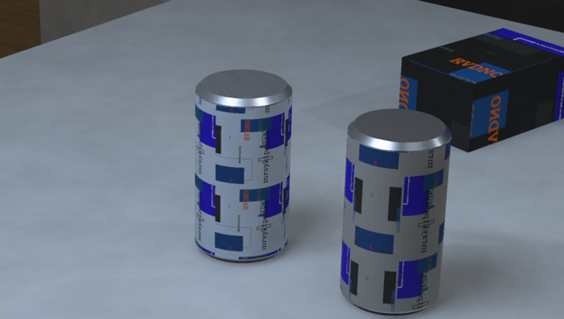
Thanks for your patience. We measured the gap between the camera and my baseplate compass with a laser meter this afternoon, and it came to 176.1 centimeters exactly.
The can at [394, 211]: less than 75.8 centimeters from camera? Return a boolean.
false

